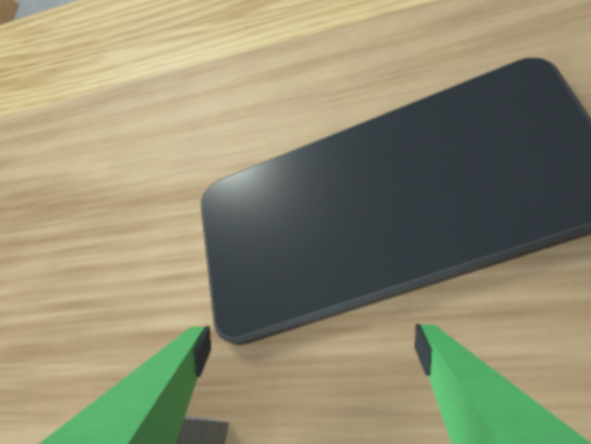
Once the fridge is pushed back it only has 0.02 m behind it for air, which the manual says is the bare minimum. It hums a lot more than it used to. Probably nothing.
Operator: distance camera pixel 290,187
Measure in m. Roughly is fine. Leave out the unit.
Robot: 0.2
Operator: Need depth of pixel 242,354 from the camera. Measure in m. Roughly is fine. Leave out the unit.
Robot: 0.19
